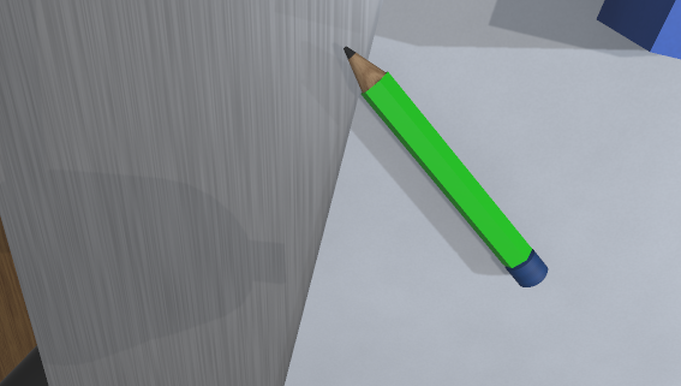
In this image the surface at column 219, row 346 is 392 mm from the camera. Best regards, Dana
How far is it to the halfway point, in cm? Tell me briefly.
That comes to 19.6 cm.
